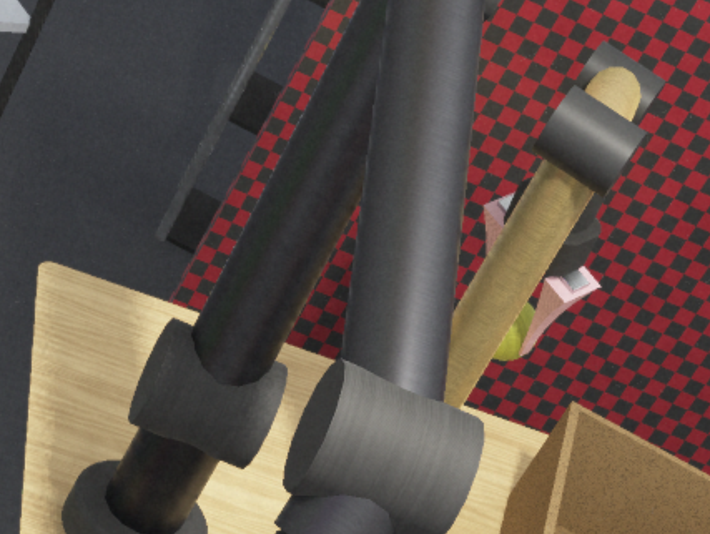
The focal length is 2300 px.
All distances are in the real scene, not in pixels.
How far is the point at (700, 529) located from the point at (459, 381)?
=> 0.43 m.
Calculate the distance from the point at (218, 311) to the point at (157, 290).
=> 2.21 m.
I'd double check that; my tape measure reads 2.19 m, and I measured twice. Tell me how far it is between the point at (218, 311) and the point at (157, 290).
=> 2.19 m.
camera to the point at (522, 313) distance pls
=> 2.06 m.
